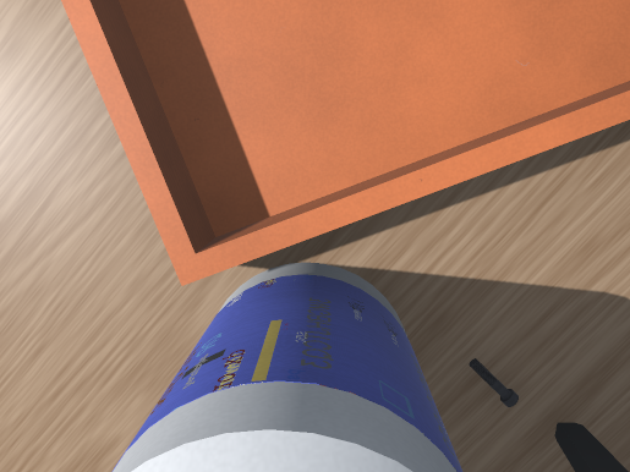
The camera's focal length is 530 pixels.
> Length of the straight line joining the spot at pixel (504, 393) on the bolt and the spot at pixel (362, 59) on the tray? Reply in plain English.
Just about 103 millimetres.
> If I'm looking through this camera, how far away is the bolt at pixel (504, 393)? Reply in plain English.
155 millimetres, roughly.
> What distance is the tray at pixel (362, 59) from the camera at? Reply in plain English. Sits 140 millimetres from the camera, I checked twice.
The depth is 140 millimetres.
